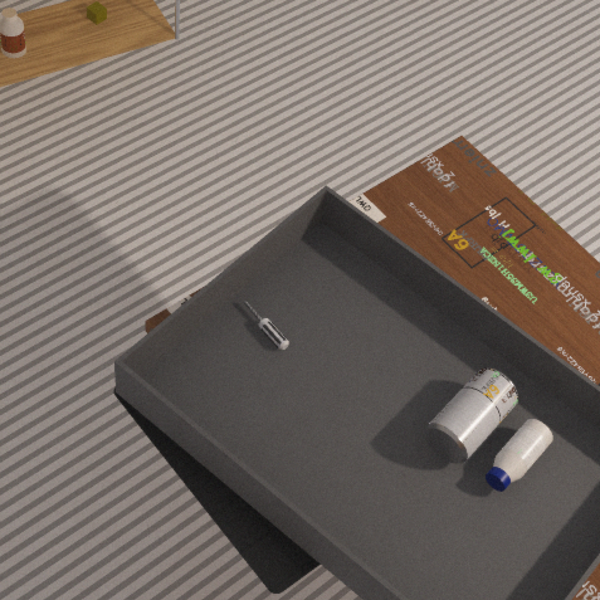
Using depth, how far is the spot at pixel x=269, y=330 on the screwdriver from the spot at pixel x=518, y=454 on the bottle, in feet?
roughly 1.2 feet

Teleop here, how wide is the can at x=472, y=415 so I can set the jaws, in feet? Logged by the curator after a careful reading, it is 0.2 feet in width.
0.2 feet

